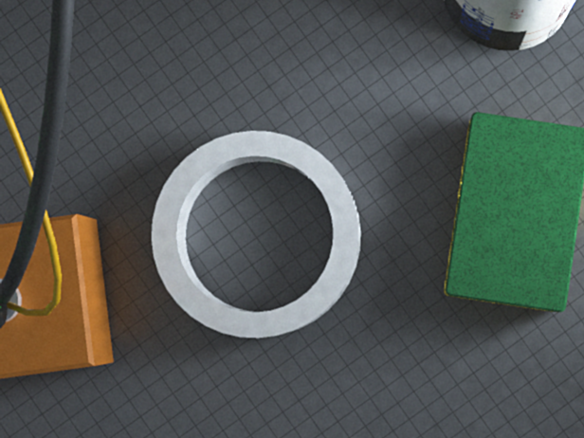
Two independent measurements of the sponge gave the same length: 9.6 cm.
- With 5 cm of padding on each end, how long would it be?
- 19.6 cm
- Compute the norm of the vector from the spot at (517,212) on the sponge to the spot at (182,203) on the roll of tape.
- around 17.5 cm
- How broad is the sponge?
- around 6.3 cm
